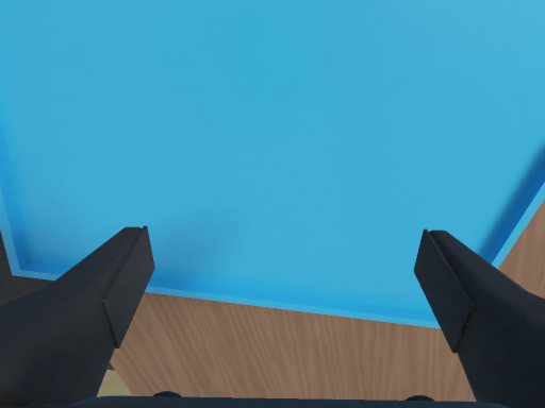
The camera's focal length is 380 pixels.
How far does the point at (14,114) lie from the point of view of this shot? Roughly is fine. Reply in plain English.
Roughly 18cm from the viewpoint.
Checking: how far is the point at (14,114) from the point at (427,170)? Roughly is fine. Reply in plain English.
They're about 21cm apart.
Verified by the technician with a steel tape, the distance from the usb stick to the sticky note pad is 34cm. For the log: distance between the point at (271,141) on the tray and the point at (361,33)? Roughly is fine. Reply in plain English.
That's roughly 6cm.
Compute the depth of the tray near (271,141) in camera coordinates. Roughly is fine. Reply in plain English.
Estimated at 19cm.
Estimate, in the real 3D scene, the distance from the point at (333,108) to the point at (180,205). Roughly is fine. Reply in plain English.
10cm or so.
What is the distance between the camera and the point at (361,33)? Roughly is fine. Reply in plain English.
Approximately 16cm.
